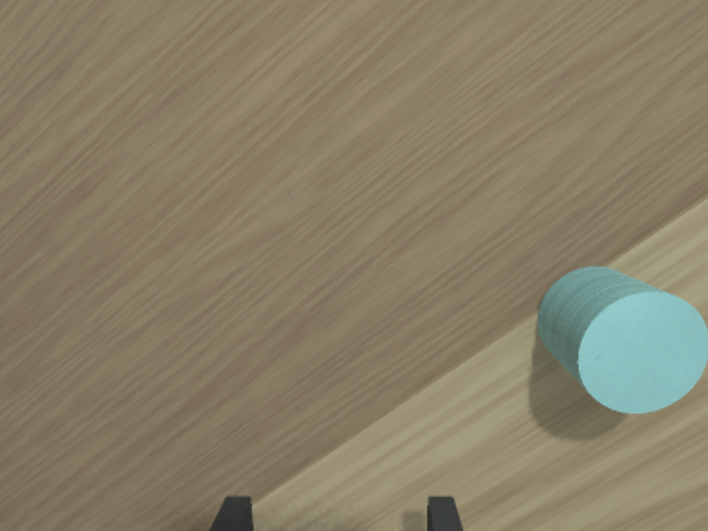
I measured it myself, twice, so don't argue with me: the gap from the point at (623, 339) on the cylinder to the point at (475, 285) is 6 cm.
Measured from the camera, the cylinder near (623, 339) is 17 cm away.
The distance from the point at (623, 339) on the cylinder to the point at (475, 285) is 6 cm.
